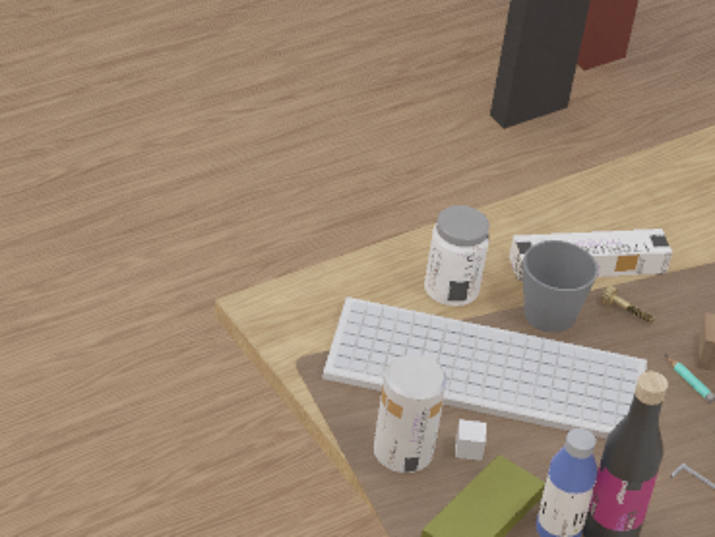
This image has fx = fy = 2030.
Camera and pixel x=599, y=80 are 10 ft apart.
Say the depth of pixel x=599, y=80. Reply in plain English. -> It's 10 ft away.
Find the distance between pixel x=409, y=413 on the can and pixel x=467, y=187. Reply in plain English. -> I get 4.1 ft.
